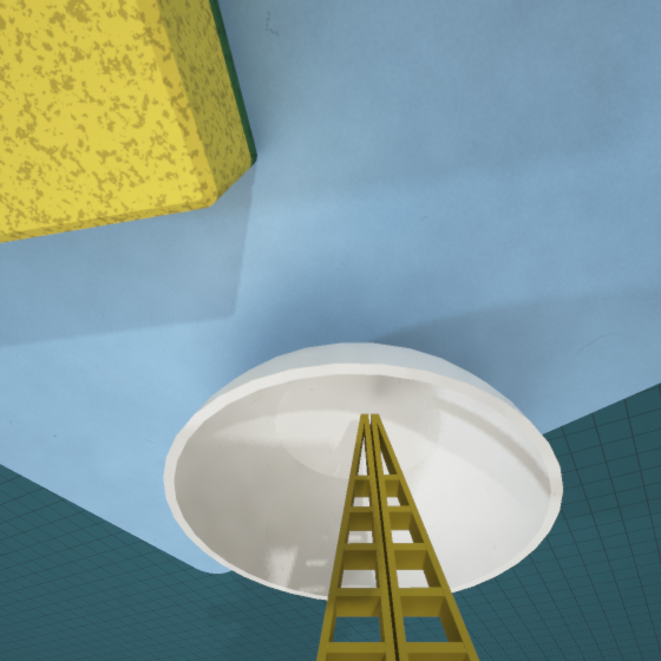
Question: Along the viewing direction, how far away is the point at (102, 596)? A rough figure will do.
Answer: roughly 0.25 m

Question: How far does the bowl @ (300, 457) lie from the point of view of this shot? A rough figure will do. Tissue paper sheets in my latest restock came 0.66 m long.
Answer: roughly 0.16 m

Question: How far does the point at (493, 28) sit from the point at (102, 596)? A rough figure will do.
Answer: roughly 0.34 m

